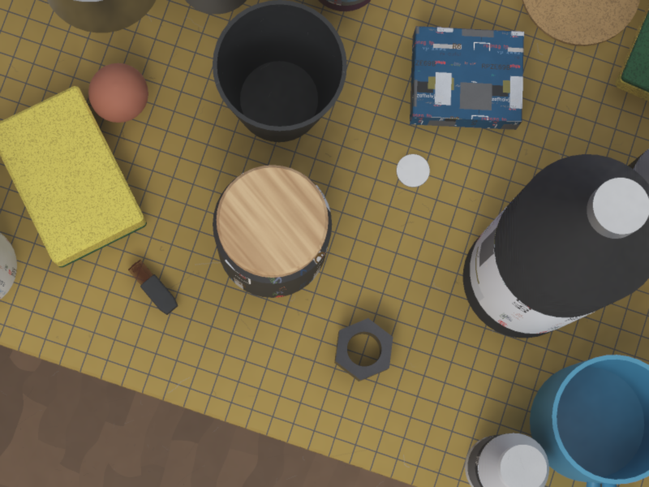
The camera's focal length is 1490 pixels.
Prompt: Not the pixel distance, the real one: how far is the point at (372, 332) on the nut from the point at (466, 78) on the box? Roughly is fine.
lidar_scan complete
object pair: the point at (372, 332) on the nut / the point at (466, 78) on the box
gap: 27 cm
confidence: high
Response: 27 cm.

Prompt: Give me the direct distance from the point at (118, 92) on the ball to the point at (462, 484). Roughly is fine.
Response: Approximately 51 cm.

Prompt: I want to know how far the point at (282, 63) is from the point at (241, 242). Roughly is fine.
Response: Approximately 26 cm.

